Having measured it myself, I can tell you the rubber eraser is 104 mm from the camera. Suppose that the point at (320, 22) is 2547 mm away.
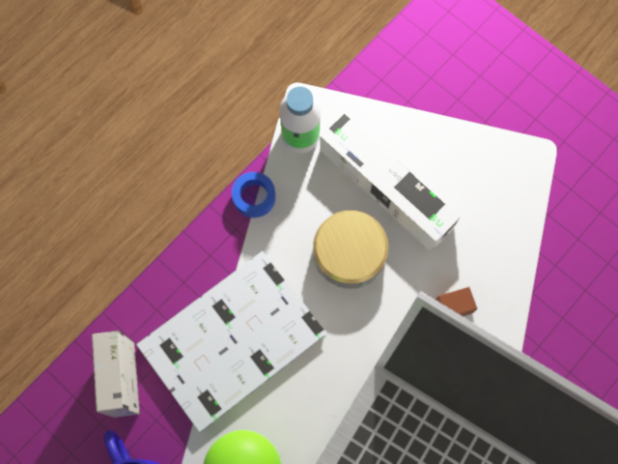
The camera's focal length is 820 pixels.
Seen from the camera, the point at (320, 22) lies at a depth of 2547 mm.
